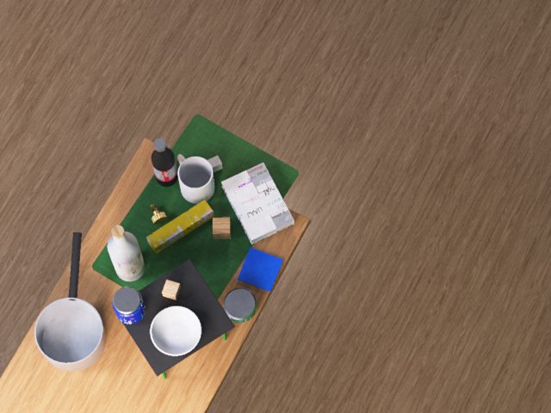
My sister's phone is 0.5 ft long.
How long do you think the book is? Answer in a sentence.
I'd say 0.6 ft.
